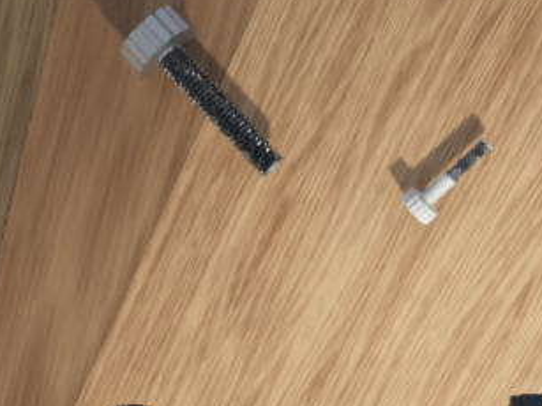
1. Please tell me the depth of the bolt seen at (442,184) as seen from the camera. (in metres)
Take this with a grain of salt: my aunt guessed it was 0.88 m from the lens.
~0.432 m
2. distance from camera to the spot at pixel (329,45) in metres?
~0.449 m
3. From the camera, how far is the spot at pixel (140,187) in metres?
~0.486 m
